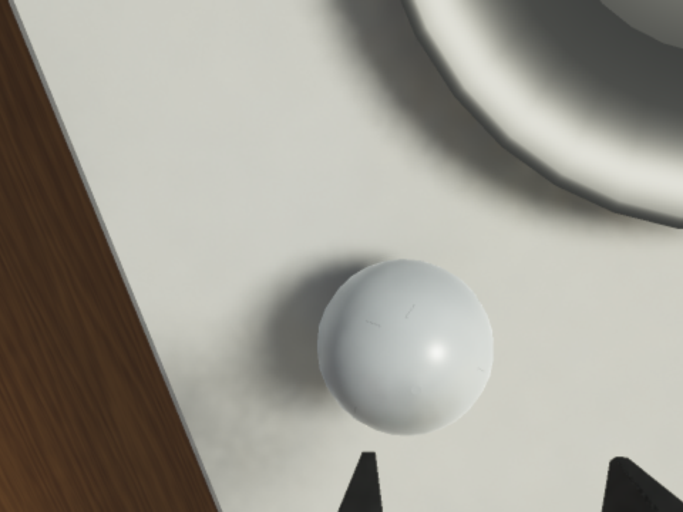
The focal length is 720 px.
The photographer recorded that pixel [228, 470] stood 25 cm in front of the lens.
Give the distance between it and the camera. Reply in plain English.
Along the camera's viewing axis, pixel [228, 470] is 25 cm out.
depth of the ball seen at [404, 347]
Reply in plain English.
The distance from the camera to the ball seen at [404, 347] is 18.4 cm.
